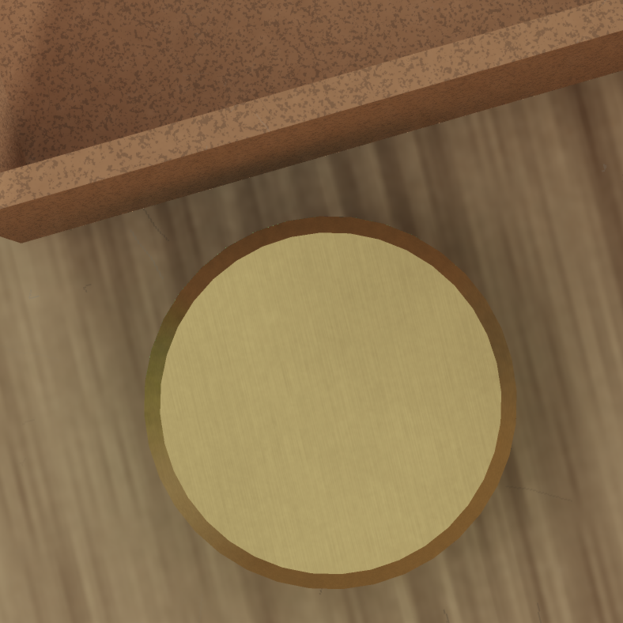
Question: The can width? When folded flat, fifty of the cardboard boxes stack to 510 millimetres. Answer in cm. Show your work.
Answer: Depth ≈ 36.5 cm
Opposite edges: (154, 461), (506, 343)
Size in pixels = √((506 − 154)² + (461 − 343)²) = 371 px
Focal length ≈ 1610 px
Actual size = depth × size in pixels / focal length = 36.5 × 371 / 1610 = 8.4 cm
